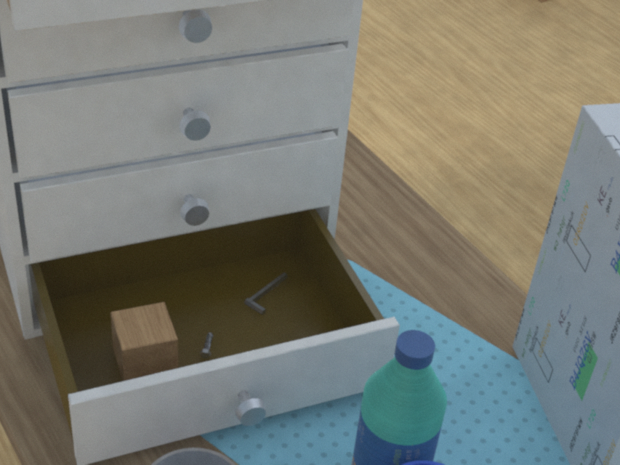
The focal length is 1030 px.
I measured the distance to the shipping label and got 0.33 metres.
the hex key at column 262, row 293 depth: 1.09 metres.
